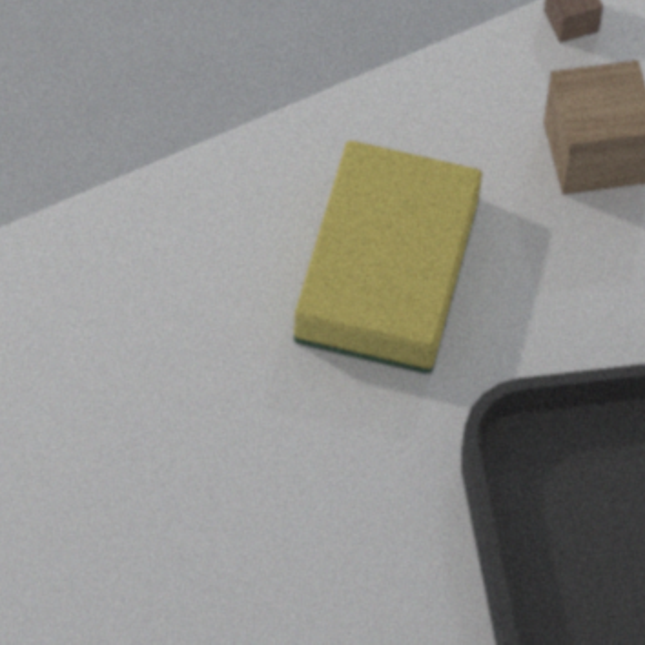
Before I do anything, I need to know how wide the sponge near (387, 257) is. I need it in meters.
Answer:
0.07 m
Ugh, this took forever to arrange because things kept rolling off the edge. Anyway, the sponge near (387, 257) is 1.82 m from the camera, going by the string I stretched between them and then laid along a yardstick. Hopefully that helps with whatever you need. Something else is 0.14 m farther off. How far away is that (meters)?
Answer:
1.96 m
